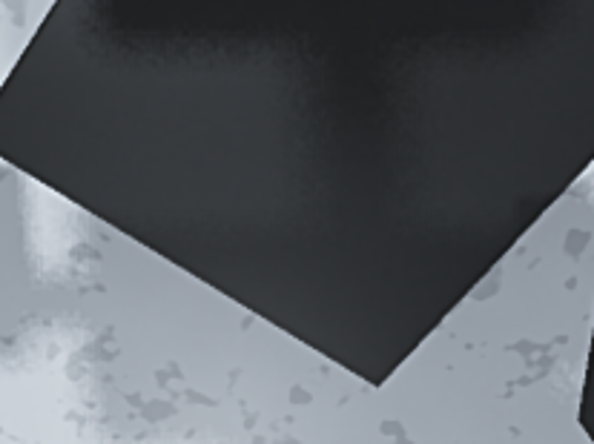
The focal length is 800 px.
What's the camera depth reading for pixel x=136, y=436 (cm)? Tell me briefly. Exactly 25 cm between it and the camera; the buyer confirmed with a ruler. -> Depth: 25 cm.
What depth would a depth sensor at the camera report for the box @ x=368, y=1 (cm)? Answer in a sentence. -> It's 16 cm away.
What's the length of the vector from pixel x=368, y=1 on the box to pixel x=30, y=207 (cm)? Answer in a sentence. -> It comes to 11 cm.
